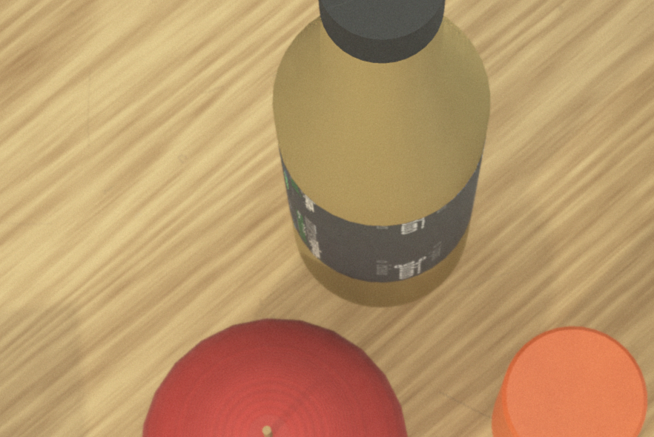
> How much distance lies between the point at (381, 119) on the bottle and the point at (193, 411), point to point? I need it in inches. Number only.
5.2
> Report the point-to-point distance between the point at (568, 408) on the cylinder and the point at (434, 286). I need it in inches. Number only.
3.3
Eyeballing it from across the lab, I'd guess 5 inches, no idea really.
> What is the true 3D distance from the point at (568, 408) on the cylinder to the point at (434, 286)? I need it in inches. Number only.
3.3
